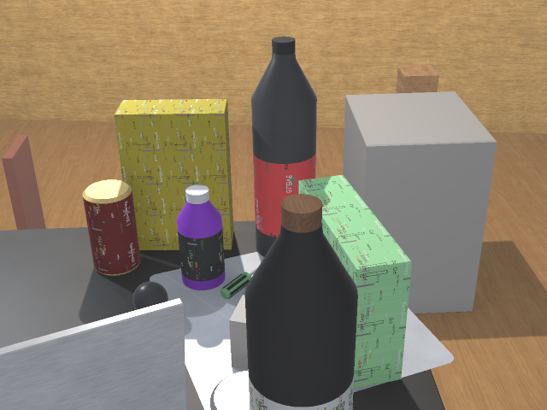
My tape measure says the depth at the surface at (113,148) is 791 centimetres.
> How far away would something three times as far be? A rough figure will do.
That comes to 2373 centimetres.
